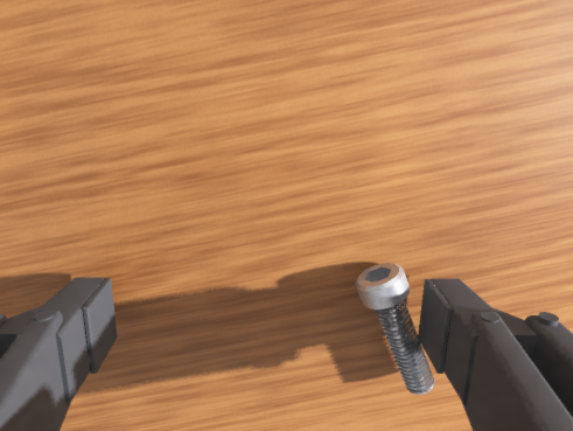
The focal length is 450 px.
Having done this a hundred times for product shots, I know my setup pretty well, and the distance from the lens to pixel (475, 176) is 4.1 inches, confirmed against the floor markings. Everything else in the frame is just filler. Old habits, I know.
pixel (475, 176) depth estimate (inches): 4.1
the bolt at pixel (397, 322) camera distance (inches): 4.1
